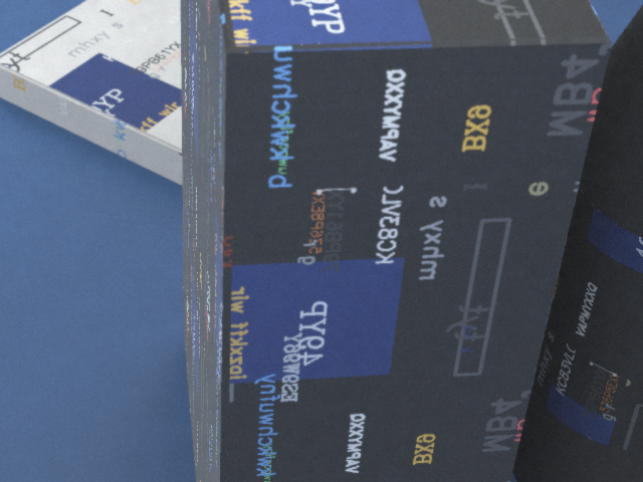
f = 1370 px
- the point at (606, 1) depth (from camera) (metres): 0.651
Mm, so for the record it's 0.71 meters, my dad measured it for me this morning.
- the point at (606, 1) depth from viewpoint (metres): 0.71
